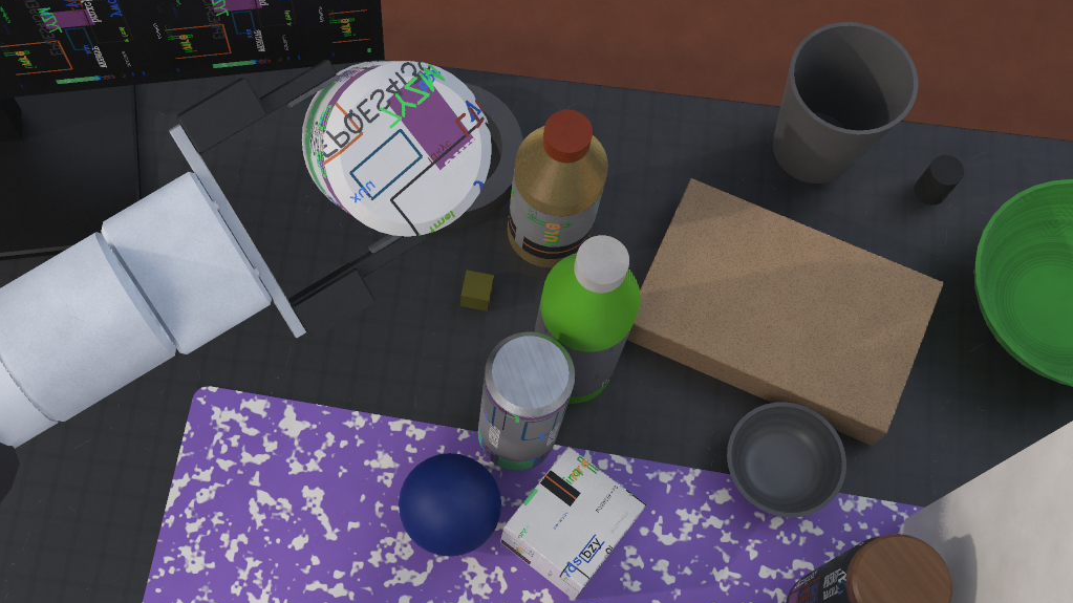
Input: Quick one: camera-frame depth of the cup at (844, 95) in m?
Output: The depth at the cup at (844, 95) is 0.902 m.
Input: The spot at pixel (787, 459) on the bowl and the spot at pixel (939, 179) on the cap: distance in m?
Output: From the spot at pixel (787, 459) on the bowl to the spot at pixel (939, 179) on the cap it is 0.231 m.
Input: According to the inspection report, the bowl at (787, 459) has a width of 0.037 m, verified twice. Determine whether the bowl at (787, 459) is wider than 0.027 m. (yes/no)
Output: Yes.
